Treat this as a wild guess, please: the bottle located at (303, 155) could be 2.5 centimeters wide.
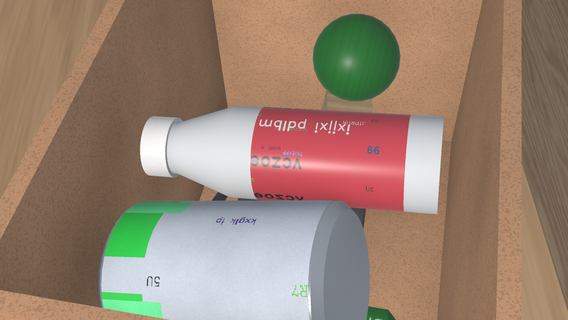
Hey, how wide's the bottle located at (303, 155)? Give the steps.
Distance from the camera ≈ 33.6 cm
Edge pixels: (287, 199), (293, 108)
Apparent size = √((293 − 287)² + (199 − 108)²) = 91 px
Focal length ≈ 720 px
Real size = distance from the camera × apparent size / focal length = 33.6 × 91 / 720 = 4.2 cm
